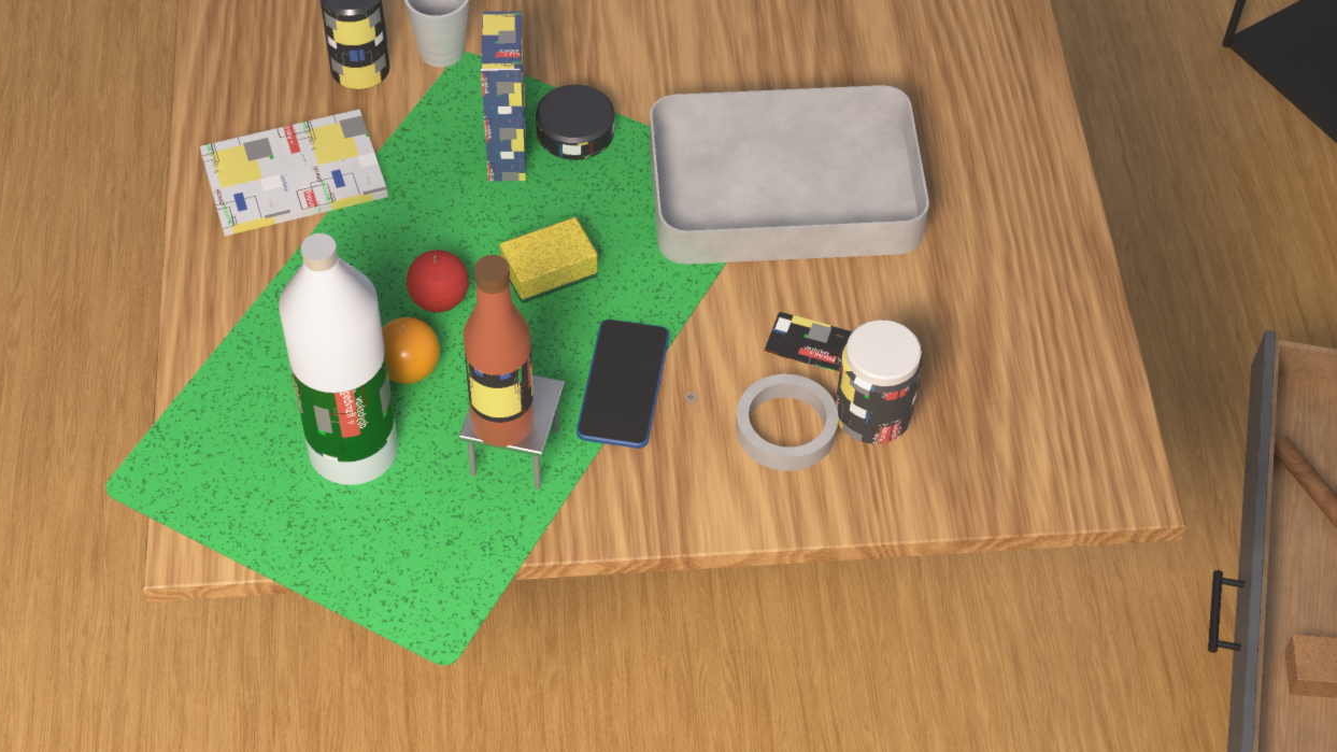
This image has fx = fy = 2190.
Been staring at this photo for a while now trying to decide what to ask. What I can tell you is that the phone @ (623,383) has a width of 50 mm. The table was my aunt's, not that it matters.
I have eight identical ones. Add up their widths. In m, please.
0.4

